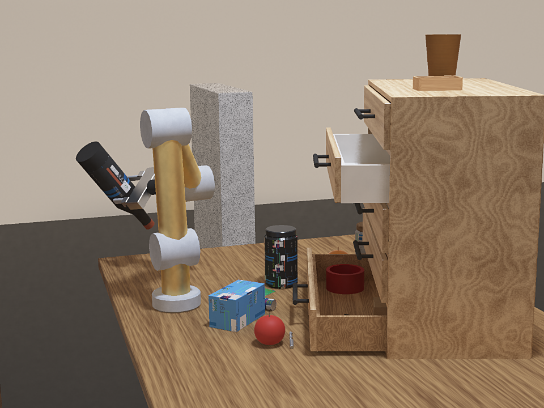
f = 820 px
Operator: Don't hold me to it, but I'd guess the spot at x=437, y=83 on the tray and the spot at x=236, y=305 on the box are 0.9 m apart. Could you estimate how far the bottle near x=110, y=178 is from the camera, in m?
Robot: ~2.19 m.
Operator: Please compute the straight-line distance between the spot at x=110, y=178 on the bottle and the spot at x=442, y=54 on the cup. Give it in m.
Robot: ~0.95 m.
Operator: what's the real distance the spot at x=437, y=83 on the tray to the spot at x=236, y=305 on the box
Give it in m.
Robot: ~0.62 m.
